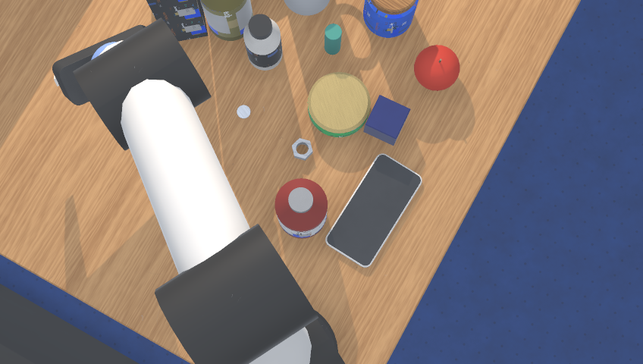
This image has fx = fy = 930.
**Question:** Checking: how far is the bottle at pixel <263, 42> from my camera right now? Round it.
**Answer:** 47 in.

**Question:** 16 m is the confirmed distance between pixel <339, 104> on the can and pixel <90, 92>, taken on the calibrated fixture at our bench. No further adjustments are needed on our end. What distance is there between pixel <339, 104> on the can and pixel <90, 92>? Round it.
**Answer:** I think there's been a mix-up: it looks like 16 in, not 16 m.

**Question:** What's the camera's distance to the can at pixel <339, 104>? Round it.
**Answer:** 49 in.

